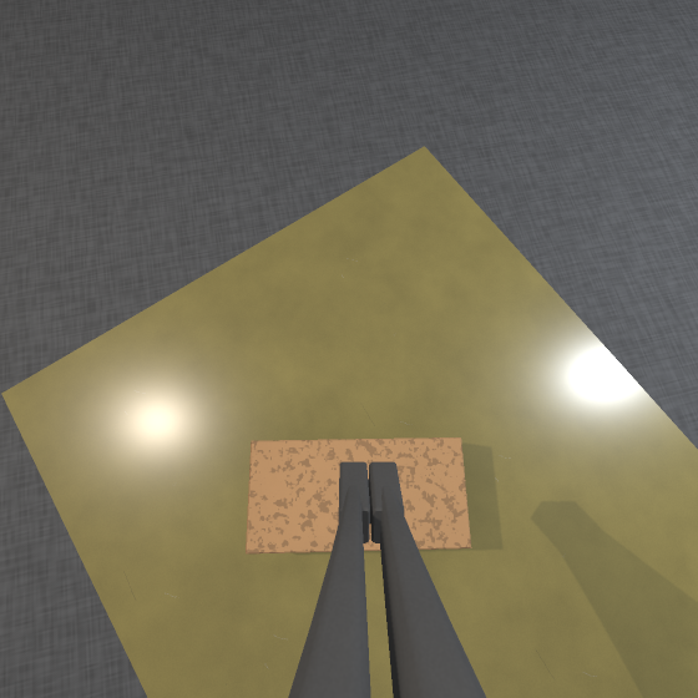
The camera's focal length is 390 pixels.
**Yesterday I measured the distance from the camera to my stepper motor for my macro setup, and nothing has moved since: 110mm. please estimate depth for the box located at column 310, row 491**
223mm

